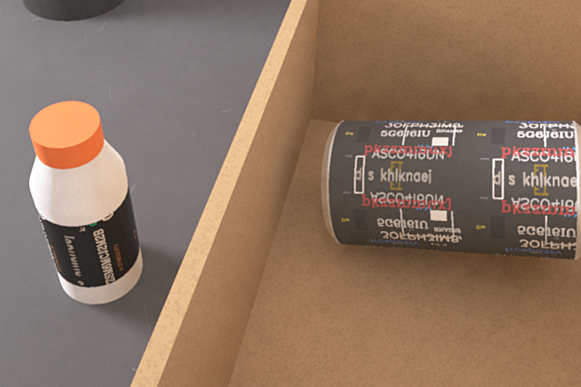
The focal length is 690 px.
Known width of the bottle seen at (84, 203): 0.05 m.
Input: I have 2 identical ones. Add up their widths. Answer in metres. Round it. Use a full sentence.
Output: Going by the figure you gave, it's 0.1 m.
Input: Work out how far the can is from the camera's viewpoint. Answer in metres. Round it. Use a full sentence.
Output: The range from the camera to the can is 0.38 m.
